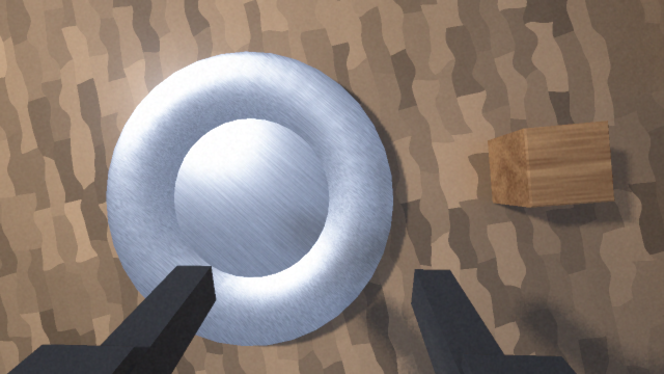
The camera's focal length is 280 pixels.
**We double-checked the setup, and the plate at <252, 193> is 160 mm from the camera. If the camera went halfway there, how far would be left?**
80 mm

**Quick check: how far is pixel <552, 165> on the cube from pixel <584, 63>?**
approximately 76 mm

